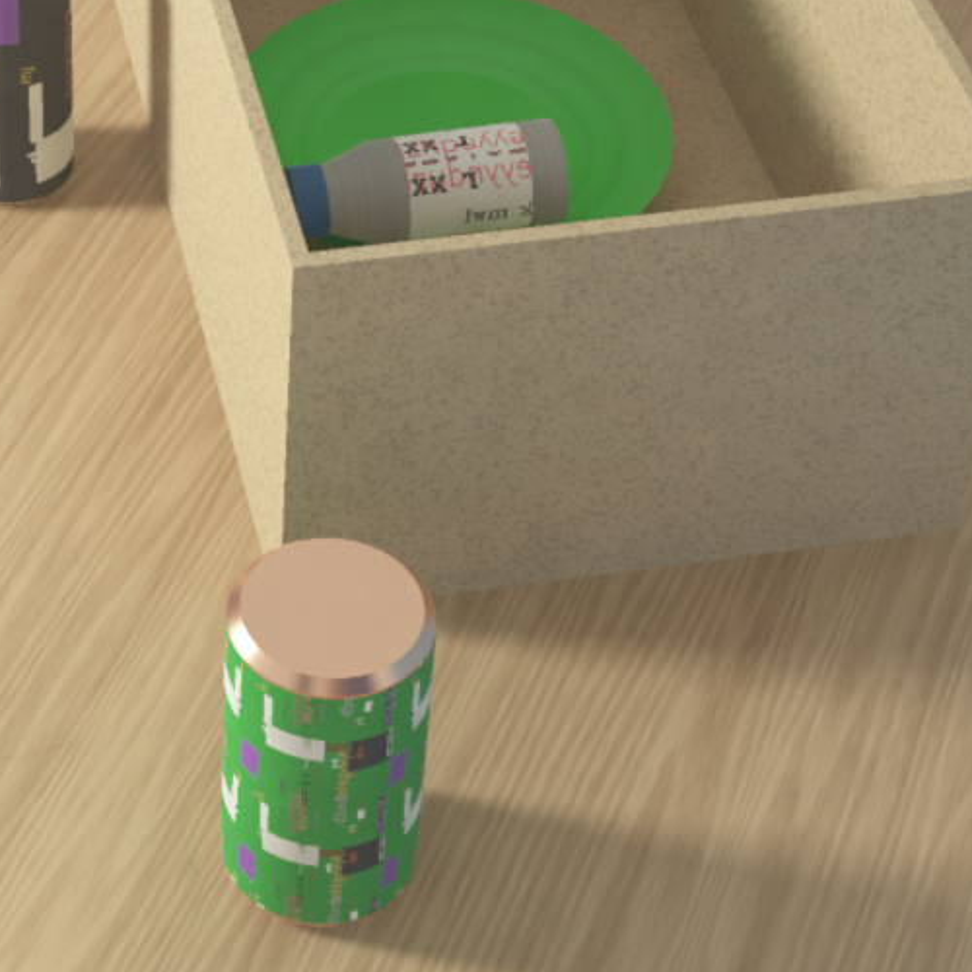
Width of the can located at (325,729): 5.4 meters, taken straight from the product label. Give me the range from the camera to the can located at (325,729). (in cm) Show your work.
5.4 meters can't be right, so I'll go by the picture.
Physical span ~ 6.4 cm
Opposite edges: (225, 729), (427, 734)
Apparent span = sqrt((427 - 225)**2 + (734 - 729)**2) = 202 px
Focal length ~ 3100 px
Depth = focal length * physical span / apparent span = 3100 * 6.4 / 202 = 98.2 cm
